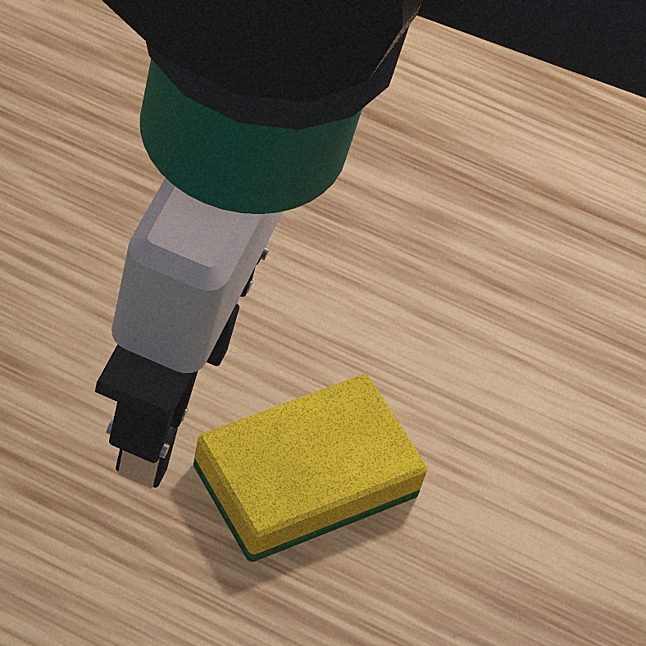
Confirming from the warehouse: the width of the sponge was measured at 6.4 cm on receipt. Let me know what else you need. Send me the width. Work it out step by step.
Physical size = 6.4 cm (given)
No estimate is needed, so the answer is 6.4 cm.
